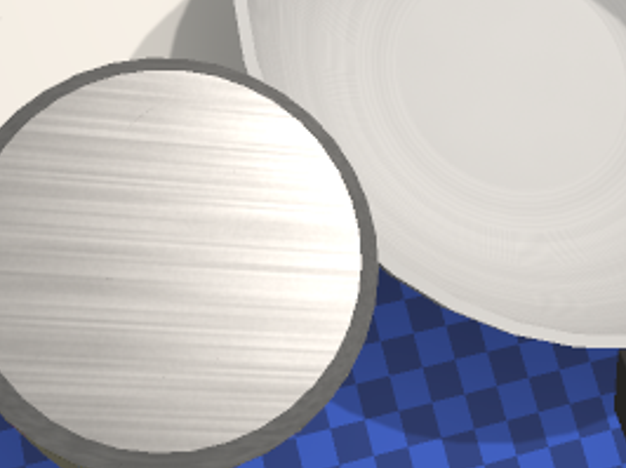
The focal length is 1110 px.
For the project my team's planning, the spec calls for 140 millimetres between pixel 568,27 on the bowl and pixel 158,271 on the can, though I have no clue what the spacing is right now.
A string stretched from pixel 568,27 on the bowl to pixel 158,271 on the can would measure 192 millimetres.
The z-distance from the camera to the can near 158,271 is 188 millimetres.
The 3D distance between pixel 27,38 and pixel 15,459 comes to 113 millimetres.
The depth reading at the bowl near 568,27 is 334 millimetres.
